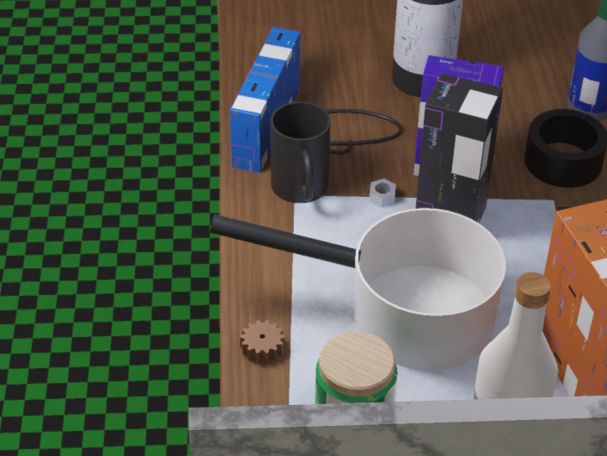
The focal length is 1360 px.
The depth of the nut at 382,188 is 1.76 m.
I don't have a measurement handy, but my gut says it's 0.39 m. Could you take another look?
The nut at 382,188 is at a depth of 1.76 m.
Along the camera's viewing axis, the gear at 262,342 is 1.55 m out.
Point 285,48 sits 1.82 m from the camera.
